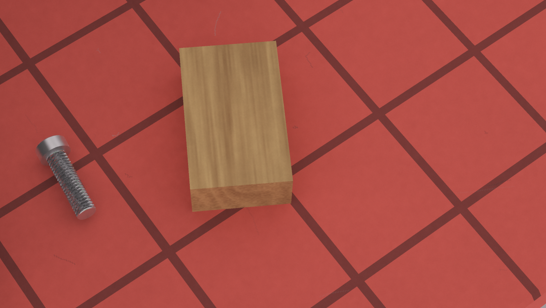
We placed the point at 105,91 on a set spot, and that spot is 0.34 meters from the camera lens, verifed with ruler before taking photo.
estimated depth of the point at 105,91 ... 0.34 meters
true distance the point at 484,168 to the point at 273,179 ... 0.063 meters
